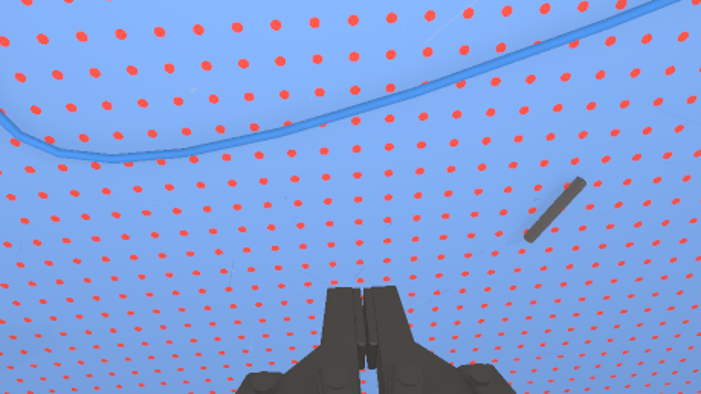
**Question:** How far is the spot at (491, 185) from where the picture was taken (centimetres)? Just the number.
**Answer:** 18.7

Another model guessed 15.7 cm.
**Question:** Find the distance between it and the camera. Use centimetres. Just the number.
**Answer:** 18.7

